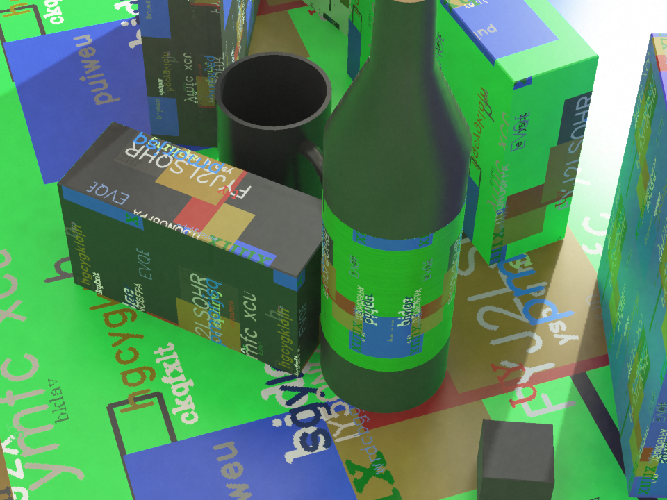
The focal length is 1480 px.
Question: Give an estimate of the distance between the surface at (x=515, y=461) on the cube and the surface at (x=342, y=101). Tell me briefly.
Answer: Somewhere around 218 mm.

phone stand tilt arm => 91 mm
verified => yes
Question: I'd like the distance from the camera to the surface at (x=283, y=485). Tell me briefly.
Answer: Roughly 833 mm from the viewpoint.

